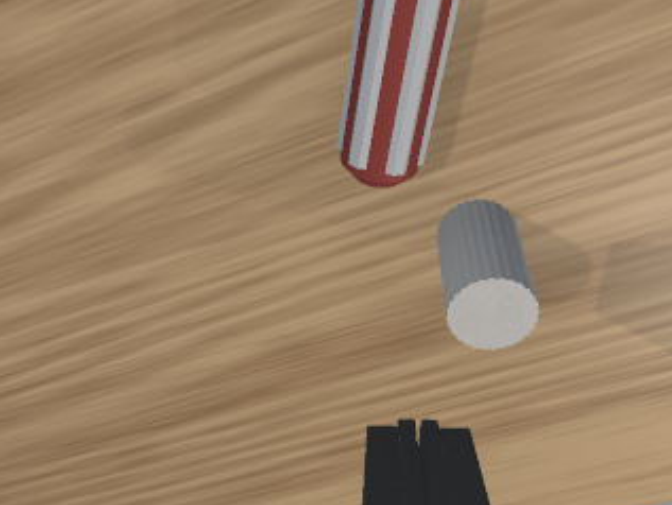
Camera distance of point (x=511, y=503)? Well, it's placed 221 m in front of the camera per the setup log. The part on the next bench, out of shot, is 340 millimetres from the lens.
It looks closer to 221 millimetres, so I'd double-check that 221 m.
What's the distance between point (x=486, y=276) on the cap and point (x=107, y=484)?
139 millimetres
